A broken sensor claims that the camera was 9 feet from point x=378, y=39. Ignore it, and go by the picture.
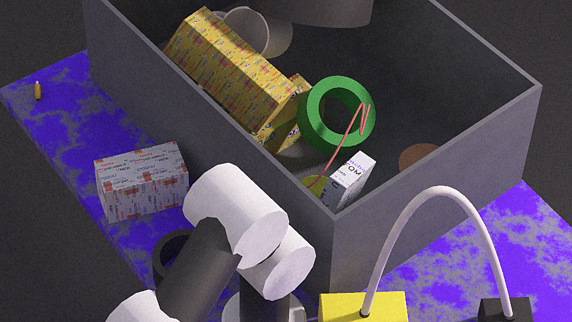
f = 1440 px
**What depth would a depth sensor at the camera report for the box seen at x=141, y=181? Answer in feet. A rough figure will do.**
7

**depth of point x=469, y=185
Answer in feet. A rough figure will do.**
7

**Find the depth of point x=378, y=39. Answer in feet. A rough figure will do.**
8

